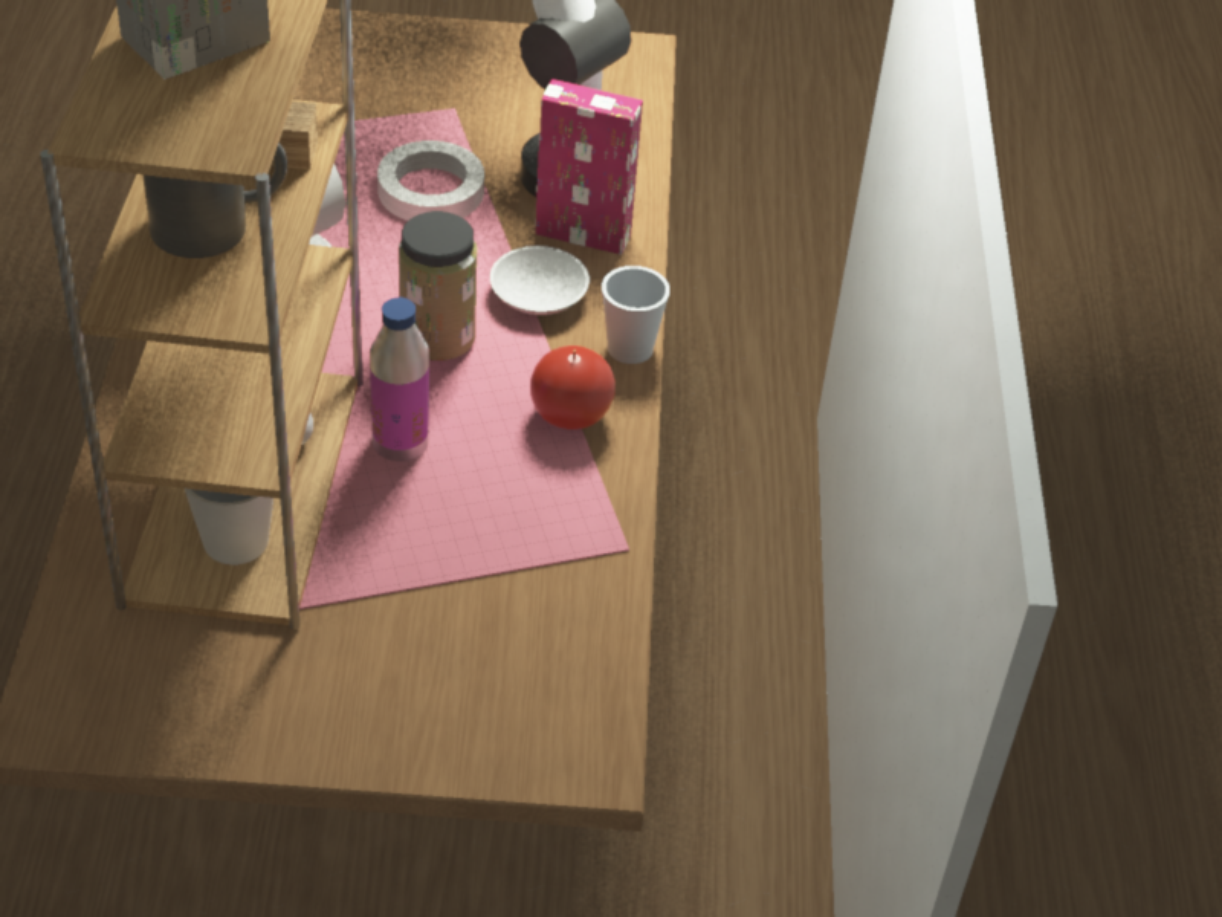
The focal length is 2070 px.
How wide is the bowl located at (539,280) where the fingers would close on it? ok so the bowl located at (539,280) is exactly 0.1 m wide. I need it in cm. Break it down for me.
Real size ≈ 10.0 cm (as stated)
No estimate is needed, so the answer is 10.0 cm.
